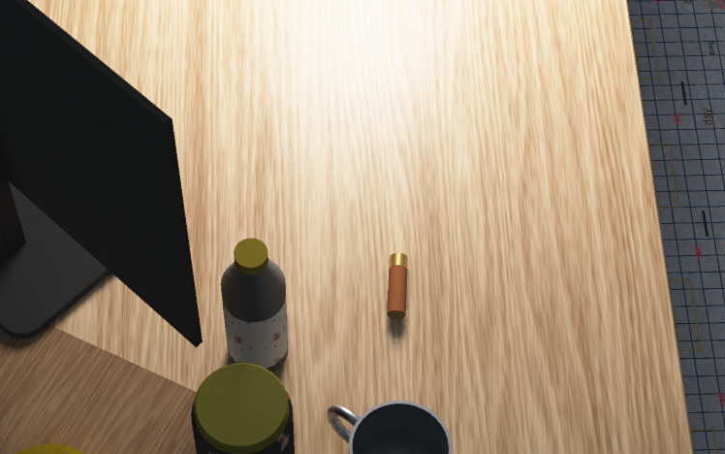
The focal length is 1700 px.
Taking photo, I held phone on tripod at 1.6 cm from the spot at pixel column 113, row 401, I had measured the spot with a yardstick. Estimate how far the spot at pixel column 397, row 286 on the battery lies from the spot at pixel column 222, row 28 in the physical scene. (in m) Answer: 0.4 meters
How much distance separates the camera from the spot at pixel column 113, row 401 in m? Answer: Roughly 1.6 meters. The 1.6 cm figure must have the wrong number or unit.
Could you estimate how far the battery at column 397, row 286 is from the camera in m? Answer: 1.7 meters
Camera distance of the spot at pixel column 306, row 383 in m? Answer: 1.6 meters
